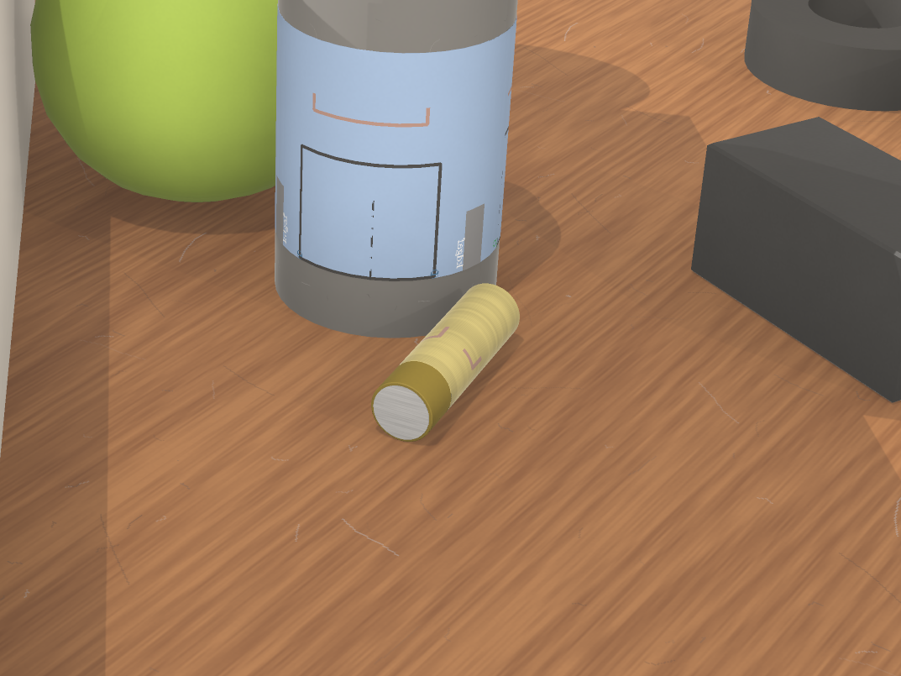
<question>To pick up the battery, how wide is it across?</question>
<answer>~14 millimetres.</answer>
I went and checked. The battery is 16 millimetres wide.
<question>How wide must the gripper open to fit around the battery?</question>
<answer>16 millimetres.</answer>
